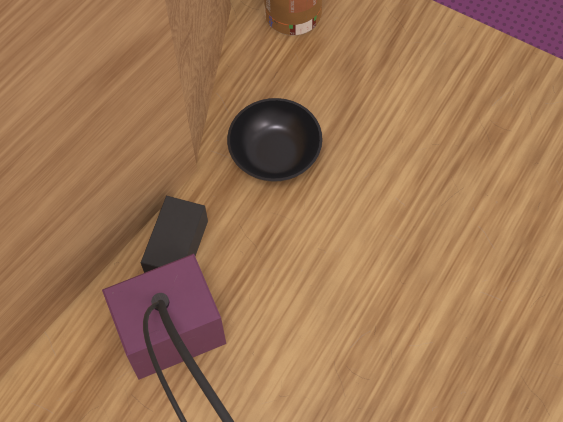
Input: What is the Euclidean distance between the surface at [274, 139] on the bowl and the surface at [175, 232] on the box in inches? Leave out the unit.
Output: 6.5
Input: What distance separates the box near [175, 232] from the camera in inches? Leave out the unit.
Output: 40
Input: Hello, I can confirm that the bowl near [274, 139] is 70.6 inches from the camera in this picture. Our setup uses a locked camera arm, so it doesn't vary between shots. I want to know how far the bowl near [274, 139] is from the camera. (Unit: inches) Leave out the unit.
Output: 70.6
